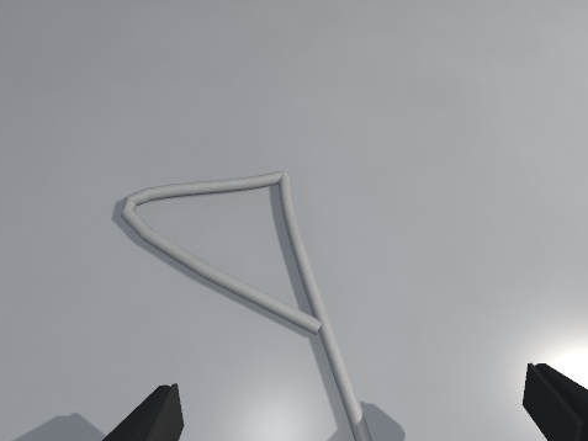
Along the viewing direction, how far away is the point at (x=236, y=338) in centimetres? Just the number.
14.7

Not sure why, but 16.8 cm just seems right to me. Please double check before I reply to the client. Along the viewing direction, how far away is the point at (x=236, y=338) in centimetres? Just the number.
14.7

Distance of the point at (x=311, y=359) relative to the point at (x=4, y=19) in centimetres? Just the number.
23.7

